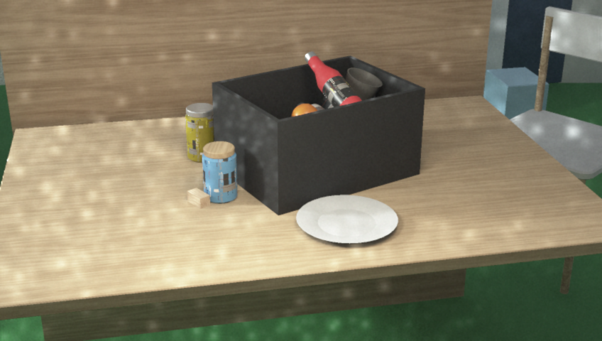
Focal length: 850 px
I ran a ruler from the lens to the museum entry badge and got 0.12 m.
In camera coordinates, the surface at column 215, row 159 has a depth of 1.88 m.
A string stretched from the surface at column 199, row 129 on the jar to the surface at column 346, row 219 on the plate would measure 0.47 m.
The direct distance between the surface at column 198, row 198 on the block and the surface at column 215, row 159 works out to 0.1 m.
